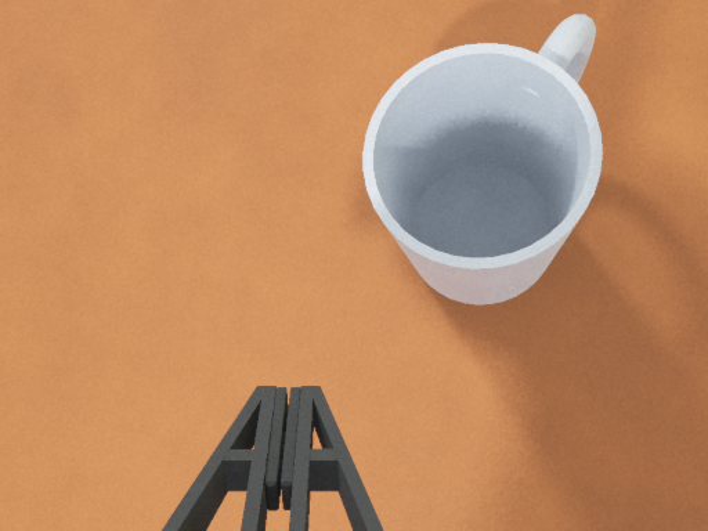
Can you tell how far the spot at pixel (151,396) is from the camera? ~0.295 m
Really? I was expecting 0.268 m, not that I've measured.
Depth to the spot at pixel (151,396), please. ~0.295 m
